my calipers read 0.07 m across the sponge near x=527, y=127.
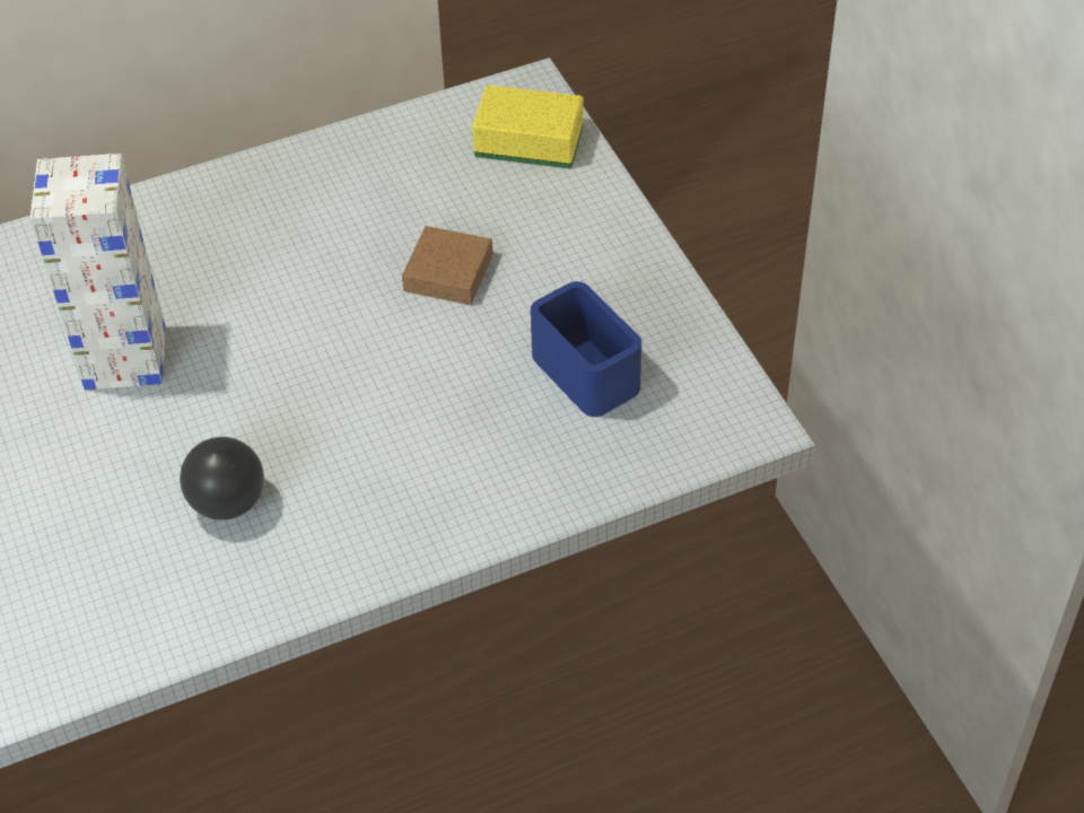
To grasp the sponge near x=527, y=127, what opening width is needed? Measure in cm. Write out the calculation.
Real size: about 7.0 cm (from the question)
No estimate is needed, so the answer is 7.0 cm.
